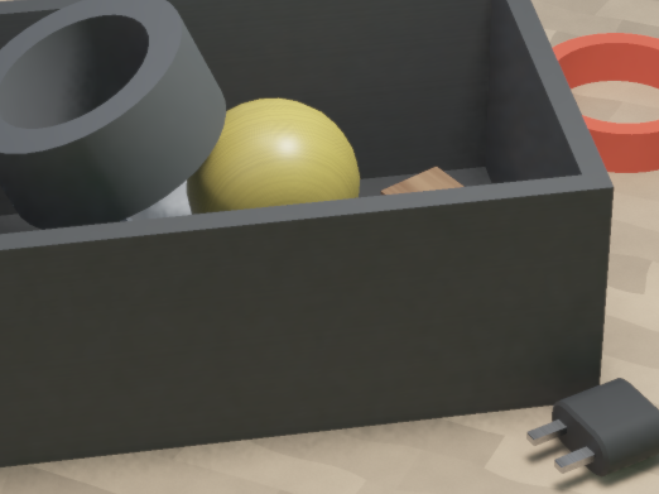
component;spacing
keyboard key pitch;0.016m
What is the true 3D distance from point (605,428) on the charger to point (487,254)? roughly 0.09m
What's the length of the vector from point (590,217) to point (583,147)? roughly 0.04m
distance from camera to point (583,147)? roughly 1.37m
